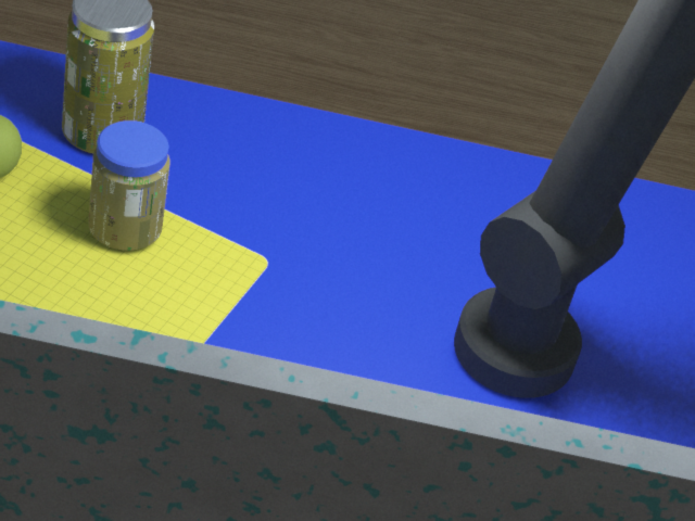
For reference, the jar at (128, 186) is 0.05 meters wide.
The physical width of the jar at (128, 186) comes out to 0.05 meters.
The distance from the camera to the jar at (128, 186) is 1.07 meters.
